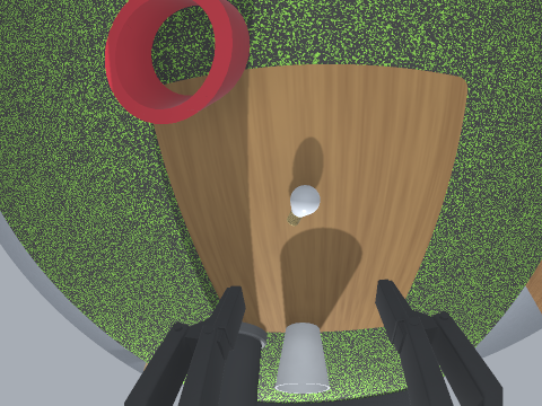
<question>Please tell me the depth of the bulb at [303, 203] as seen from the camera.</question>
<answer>20 centimeters</answer>
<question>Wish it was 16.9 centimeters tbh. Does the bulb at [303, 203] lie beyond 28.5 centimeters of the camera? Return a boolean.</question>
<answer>false</answer>
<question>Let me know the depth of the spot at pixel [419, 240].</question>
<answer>24.2 centimeters</answer>
